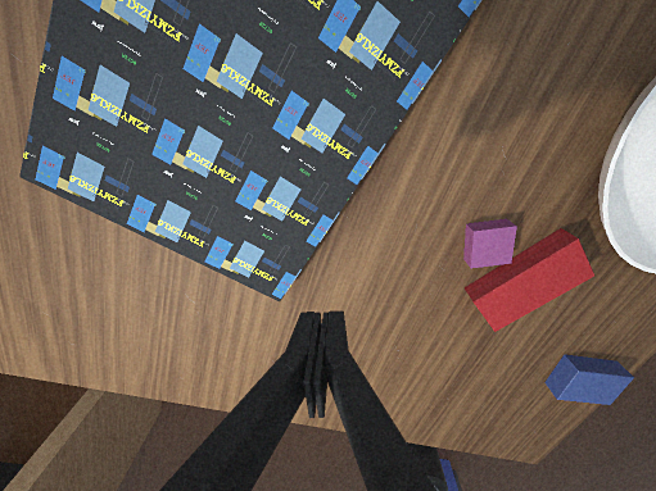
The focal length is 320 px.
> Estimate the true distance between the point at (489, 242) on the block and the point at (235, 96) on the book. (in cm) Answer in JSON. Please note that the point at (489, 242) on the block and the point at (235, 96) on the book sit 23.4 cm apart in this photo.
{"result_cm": 23.4}
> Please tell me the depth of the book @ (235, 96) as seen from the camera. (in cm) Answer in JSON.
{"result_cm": 22.8}
